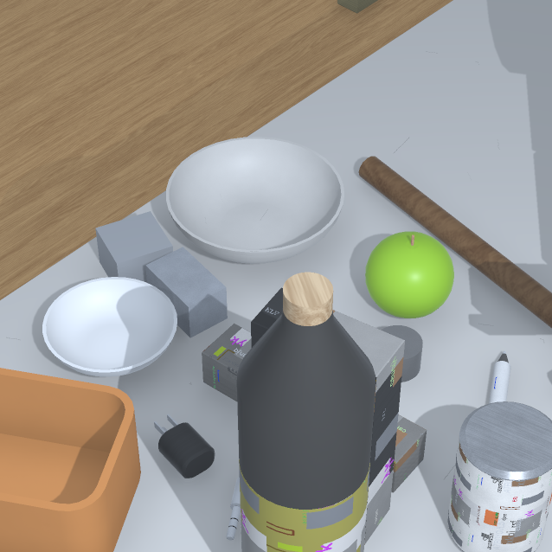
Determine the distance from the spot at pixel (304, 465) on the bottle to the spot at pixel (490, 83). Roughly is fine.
Between the spot at pixel (304, 465) on the bottle and the spot at pixel (490, 83), the distance is 29 inches.

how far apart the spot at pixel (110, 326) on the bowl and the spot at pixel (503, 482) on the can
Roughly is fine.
As the crow flies, the spot at pixel (110, 326) on the bowl to the spot at pixel (503, 482) on the can is 16 inches.

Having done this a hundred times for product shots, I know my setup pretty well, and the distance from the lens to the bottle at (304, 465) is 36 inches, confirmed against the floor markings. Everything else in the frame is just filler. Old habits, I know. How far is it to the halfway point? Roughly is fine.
That comes to 18 inches.

